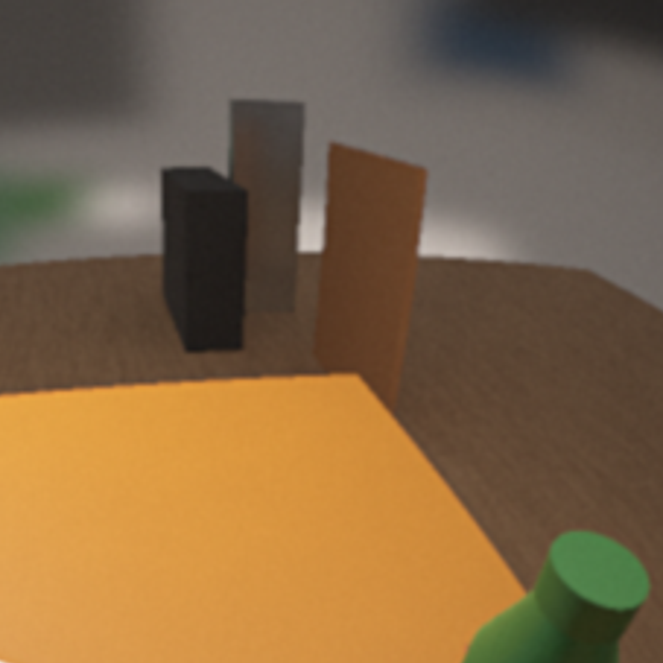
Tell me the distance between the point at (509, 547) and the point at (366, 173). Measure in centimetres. about 138.2 cm
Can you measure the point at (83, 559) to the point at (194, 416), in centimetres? about 17.5 cm
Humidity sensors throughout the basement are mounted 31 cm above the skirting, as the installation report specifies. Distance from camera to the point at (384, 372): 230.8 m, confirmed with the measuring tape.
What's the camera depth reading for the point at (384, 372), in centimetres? Roughly 230.8 cm. The 230.8 m figure must have the wrong number or unit.
